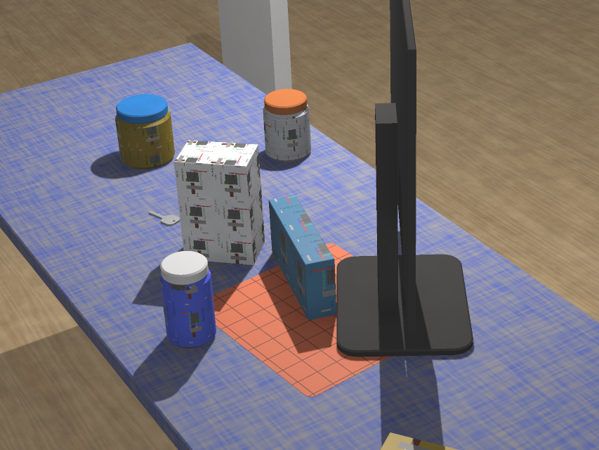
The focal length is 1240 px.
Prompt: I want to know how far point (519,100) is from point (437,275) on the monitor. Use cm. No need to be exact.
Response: They're about 254 cm apart.

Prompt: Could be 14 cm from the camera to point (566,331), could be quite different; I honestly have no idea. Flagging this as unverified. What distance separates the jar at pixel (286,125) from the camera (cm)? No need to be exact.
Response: Estimated at 195 cm.

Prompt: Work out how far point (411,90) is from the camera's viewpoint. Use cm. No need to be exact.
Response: Roughly 119 cm from the viewpoint.

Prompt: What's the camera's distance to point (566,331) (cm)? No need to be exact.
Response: Around 157 cm.

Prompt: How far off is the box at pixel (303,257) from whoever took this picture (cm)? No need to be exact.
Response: The depth is 158 cm.

